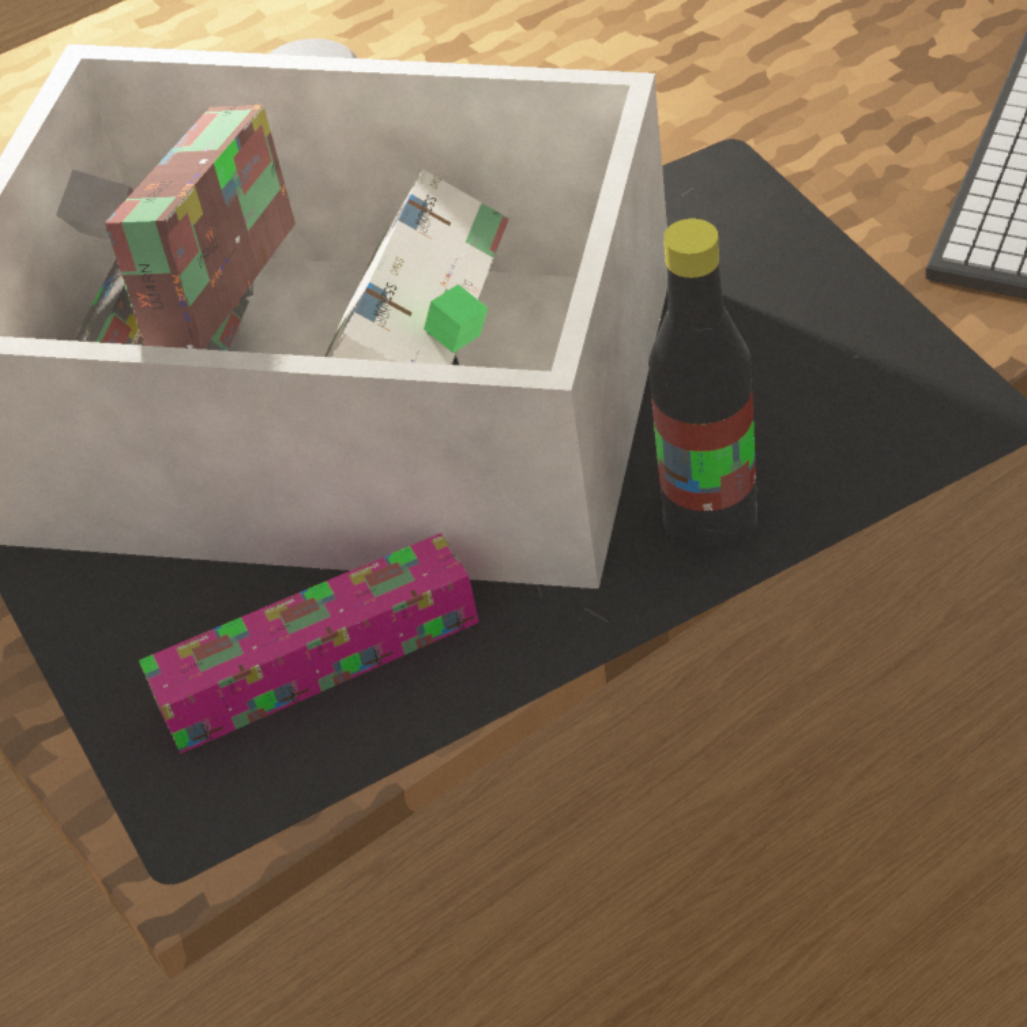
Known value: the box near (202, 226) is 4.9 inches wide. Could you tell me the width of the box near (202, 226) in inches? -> 4.9 inches
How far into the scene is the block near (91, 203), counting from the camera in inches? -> 65.8 inches
